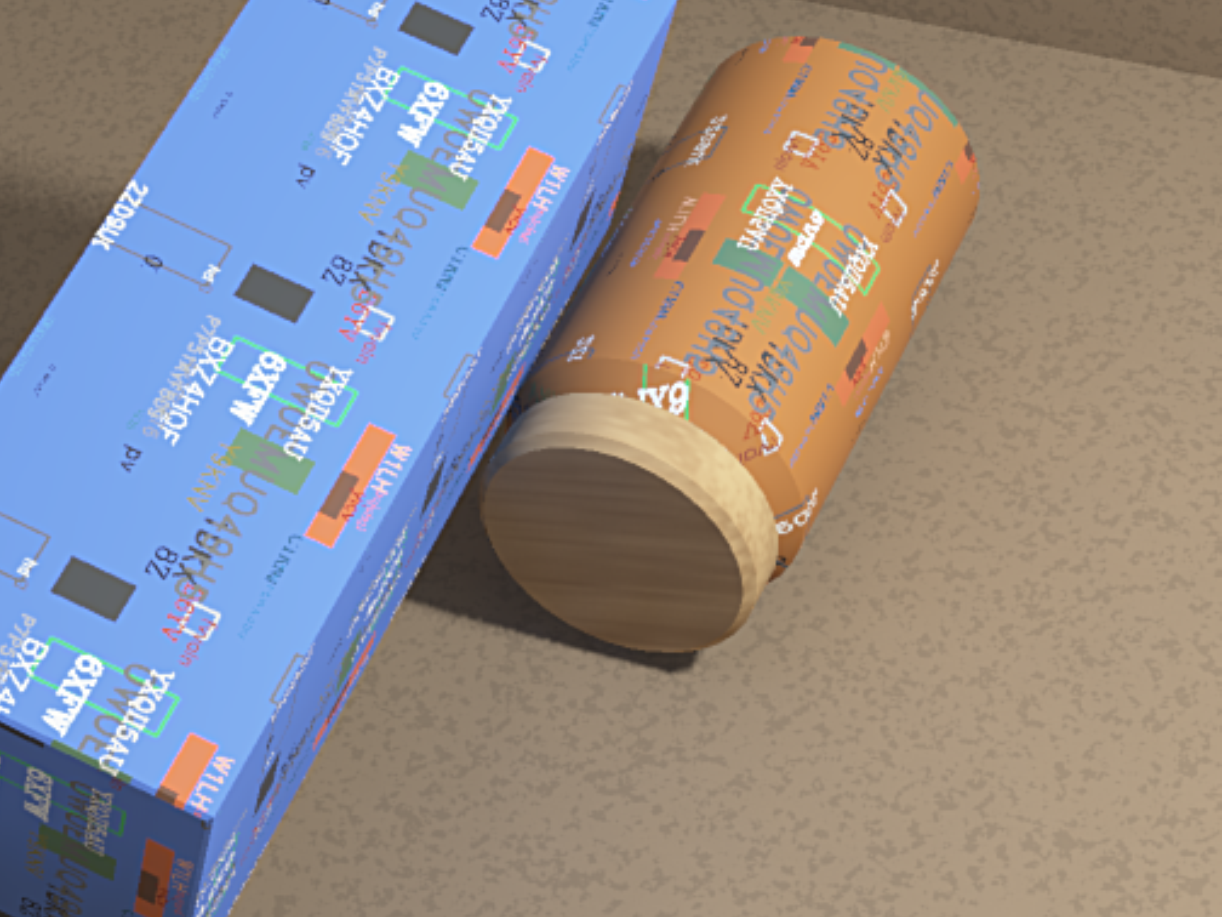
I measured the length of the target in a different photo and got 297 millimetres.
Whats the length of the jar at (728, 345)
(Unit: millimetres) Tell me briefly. Roughly 131 mm.
